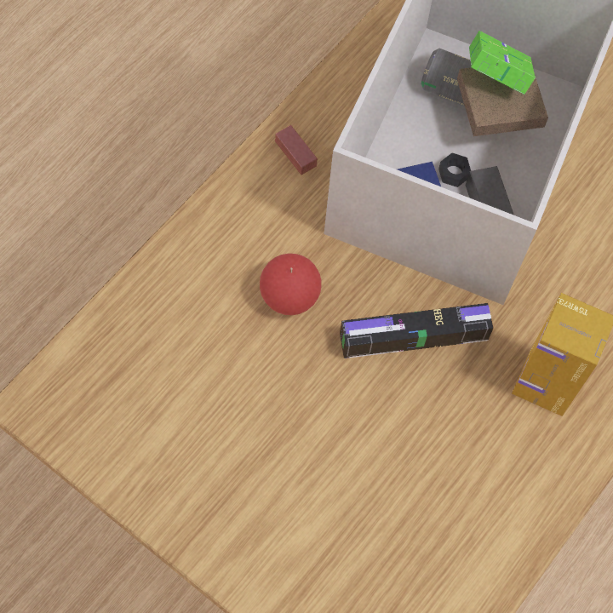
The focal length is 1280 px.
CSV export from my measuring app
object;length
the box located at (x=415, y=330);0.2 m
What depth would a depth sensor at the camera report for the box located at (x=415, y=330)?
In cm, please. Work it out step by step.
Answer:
Physical span ≈ 20.0 cm (as stated)
Edge pixels: (340, 339), (491, 321)
Apparent span = √((491 - 340)² + (339 - 321)²) = 152 px
Distance = focal length · physical span / apparent span = 1280 · 20.0 / 152 = 168.4 cm
